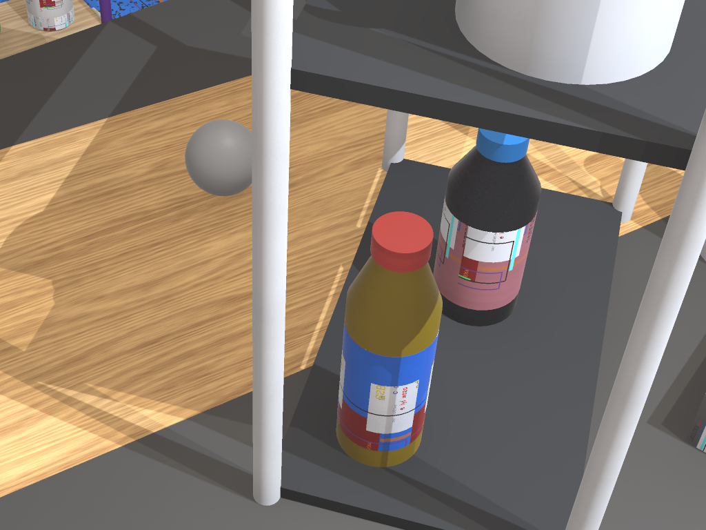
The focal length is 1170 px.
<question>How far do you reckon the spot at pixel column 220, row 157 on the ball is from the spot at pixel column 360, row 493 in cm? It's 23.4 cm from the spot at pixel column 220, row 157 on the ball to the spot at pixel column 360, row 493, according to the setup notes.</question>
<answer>23.4</answer>
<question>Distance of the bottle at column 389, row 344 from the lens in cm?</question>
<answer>51.9</answer>
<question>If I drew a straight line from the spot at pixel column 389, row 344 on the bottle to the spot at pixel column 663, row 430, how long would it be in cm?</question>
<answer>18.9</answer>
